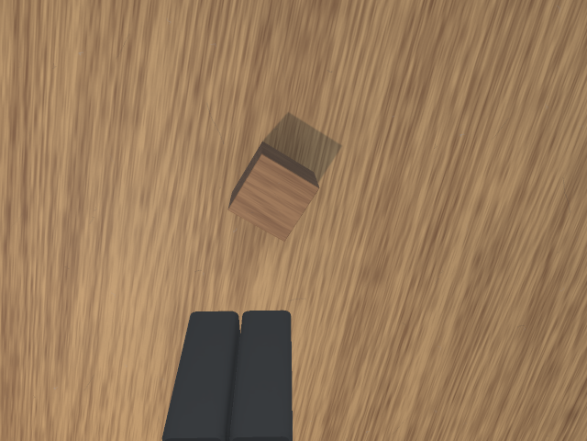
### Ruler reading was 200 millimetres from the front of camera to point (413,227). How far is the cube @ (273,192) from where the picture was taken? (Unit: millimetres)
169 millimetres

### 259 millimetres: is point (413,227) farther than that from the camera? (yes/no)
no

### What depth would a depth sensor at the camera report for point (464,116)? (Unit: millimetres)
187 millimetres

